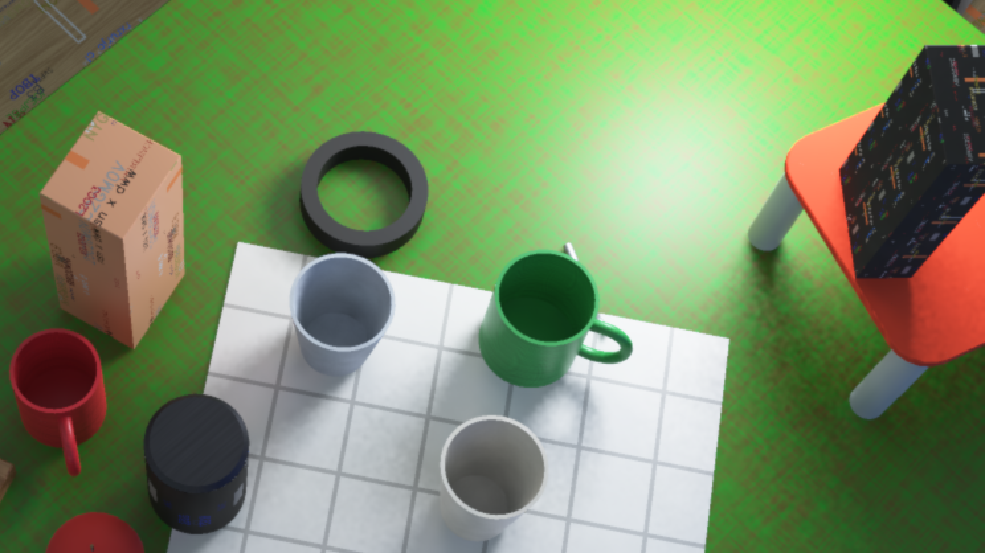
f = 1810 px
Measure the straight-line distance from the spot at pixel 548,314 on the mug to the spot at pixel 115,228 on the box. 38 centimeters
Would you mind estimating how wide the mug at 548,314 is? 9 centimeters
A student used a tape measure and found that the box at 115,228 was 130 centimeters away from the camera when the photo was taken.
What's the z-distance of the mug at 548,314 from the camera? 152 centimeters
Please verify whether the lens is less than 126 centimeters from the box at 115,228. No
